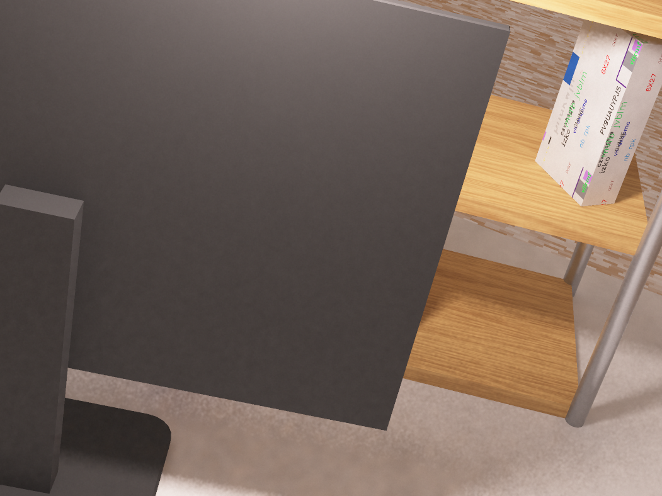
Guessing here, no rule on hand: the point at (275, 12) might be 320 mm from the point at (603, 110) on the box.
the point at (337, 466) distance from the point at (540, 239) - 1676 mm
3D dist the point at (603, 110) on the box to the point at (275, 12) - 414 mm
